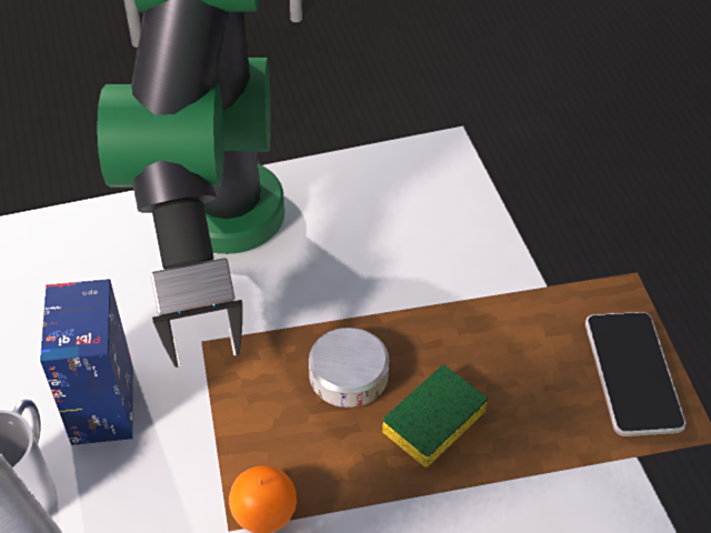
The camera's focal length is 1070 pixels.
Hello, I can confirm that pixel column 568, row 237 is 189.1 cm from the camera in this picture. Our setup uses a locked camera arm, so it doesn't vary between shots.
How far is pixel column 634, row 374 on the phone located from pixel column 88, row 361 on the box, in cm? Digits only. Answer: 50.6
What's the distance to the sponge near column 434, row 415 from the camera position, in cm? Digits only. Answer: 97.2
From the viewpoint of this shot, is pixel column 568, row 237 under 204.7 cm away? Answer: yes
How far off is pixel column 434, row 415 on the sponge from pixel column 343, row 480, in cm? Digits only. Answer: 10
